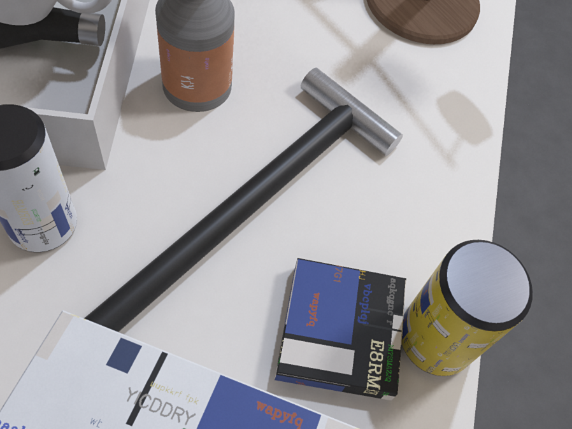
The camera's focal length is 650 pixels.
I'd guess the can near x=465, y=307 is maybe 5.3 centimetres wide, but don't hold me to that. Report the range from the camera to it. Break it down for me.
True size ~ 6.3 cm
Edges: (433, 272), (493, 344)
Size in the image = sqrt((493 - 433)**2 + (344 - 272)**2) = 94 px
Depth = focal length * true size / size in the image = 650 * 6.3 / 94 = 43.6 cm
